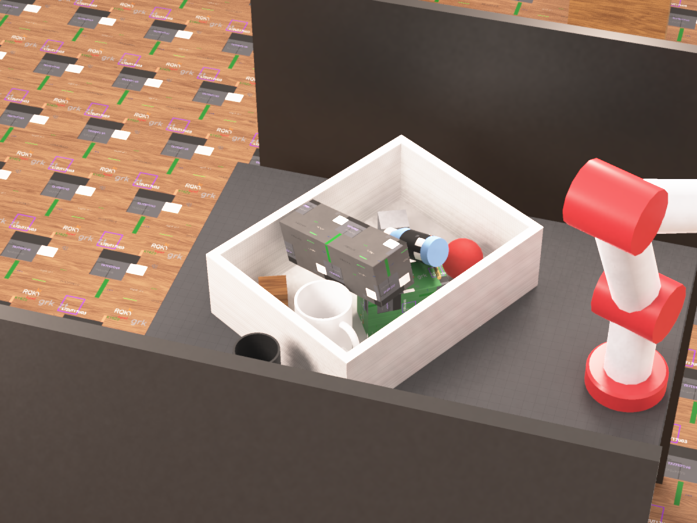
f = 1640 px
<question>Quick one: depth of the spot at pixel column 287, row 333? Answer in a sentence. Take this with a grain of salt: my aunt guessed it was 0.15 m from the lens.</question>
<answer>Relative to the camera, the spot at pixel column 287, row 333 sits at a depth of 2.33 m.</answer>
